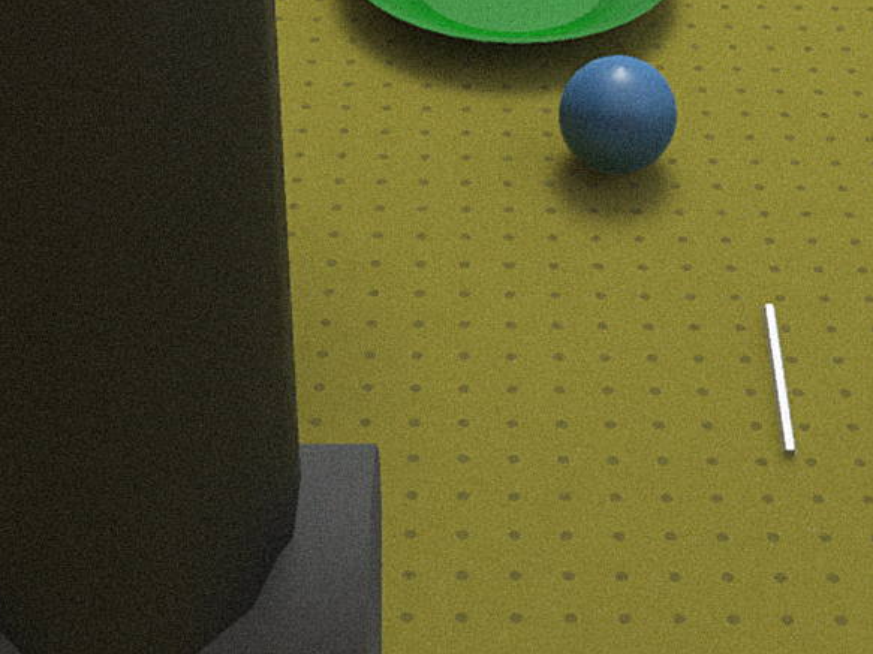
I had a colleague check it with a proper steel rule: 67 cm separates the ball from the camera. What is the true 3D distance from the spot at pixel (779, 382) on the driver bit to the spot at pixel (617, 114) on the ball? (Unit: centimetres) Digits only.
12.2
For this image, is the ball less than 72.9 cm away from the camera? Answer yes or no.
yes
